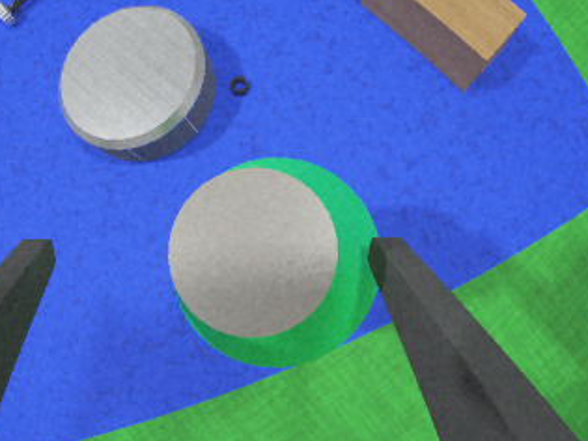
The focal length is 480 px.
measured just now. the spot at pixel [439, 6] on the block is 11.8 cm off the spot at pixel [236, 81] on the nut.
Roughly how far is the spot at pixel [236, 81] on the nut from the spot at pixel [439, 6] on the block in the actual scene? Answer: 11.8 cm
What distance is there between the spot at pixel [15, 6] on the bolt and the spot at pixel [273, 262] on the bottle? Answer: 30.2 cm
